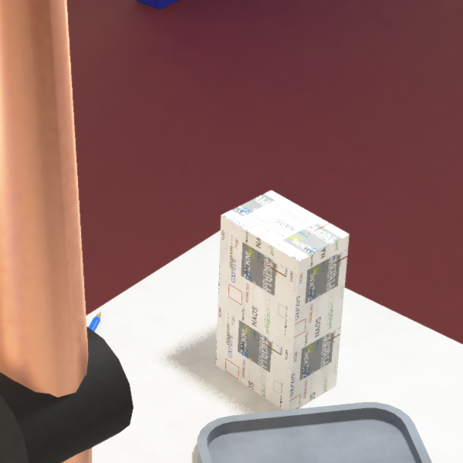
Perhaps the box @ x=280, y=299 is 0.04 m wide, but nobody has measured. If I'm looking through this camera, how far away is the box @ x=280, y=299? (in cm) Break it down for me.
Physical size ≈ 10.9 cm
Edge pixels: (217, 298), (342, 303)
Size in the image = √((342 - 217)² + (303 - 298)²) = 125 px
Focal length ≈ 1770 px
Distance from the camera = focal length × physical size / size in the image = 1770 × 10.9 / 125 = 154.3 cm
